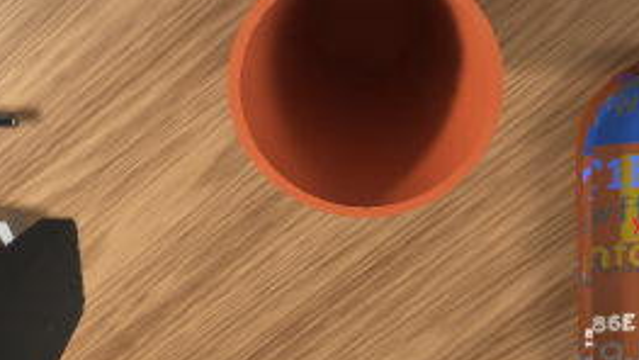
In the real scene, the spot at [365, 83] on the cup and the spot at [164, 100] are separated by 82 millimeters, point to point.
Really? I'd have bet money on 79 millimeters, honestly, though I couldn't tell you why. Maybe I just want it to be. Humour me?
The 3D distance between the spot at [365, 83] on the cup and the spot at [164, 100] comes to 82 millimeters.
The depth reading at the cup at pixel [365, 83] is 317 millimeters.
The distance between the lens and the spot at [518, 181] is 351 millimeters.
